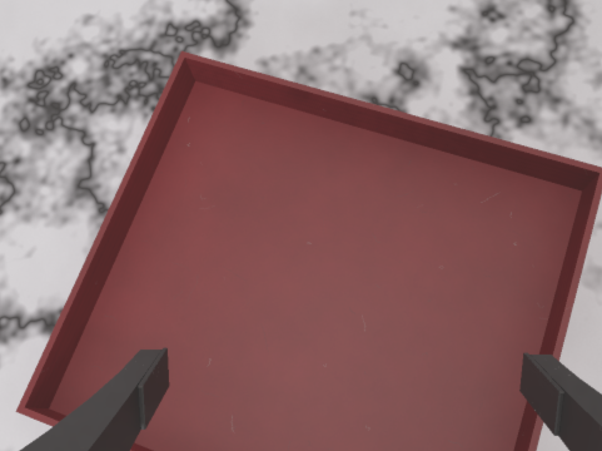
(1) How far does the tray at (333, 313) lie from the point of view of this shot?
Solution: 24.7 cm
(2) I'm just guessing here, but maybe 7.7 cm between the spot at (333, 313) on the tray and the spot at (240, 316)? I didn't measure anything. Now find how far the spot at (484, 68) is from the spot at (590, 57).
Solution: 4.8 cm
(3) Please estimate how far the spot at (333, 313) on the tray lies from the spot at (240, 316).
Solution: 4 cm
